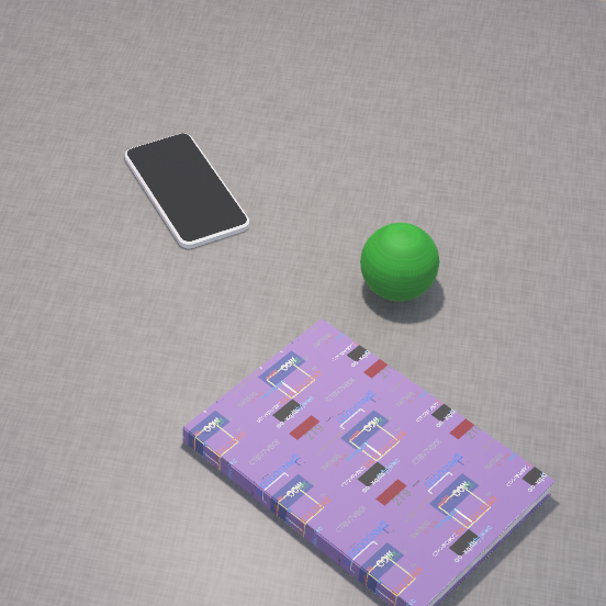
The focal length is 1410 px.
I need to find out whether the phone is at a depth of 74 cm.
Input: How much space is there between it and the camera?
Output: 129 cm
